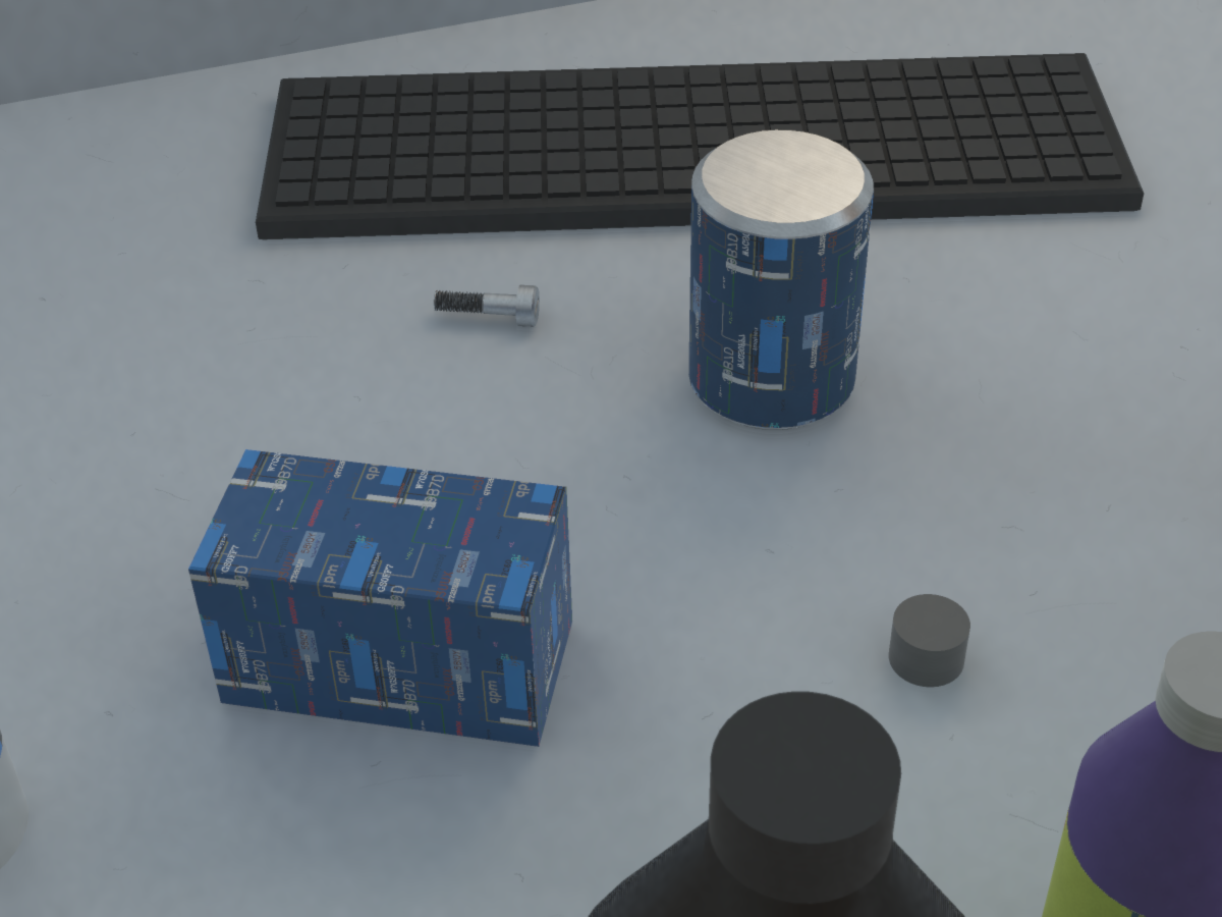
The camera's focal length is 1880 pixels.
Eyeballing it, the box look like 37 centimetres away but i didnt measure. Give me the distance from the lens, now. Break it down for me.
Real size ≈ 9.5 cm
Endpoints: (363, 721), (397, 467)
Size in the image = √((397 - 363)² + (721 - 467)²) = 256 px
Distance from the camera = focal length × real size / size in the image = 1880 × 9.5 / 256 = 69.8 cm
